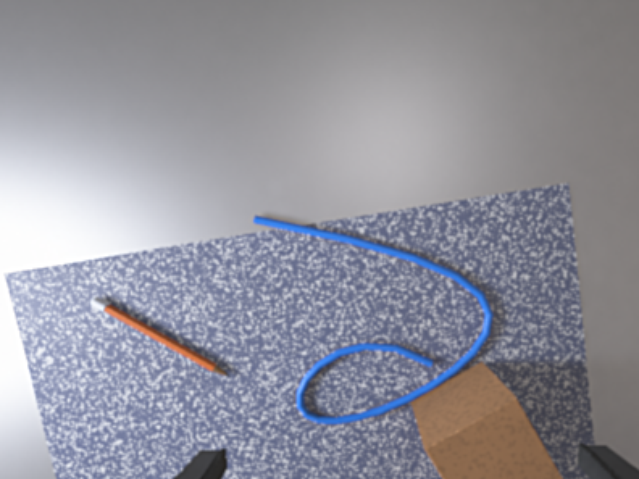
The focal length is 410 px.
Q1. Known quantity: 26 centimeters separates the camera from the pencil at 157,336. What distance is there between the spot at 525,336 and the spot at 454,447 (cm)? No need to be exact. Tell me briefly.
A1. Straight line: 9 centimeters.

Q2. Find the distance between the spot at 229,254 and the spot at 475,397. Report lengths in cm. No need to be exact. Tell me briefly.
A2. Straight line: 17 centimeters.

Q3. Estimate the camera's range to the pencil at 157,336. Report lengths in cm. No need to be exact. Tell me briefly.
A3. 26 centimeters.

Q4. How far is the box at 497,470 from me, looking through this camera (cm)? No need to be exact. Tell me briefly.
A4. It's 18 centimeters away.

